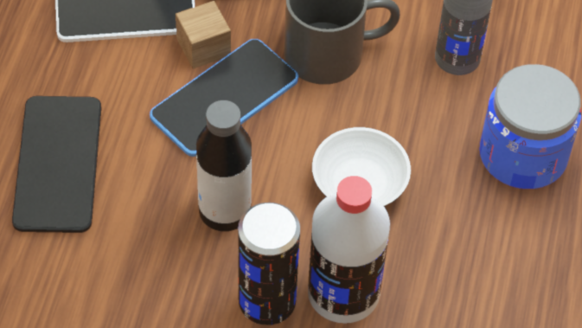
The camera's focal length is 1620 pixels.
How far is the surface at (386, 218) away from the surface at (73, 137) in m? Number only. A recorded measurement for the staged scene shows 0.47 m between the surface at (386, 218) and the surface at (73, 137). 0.47
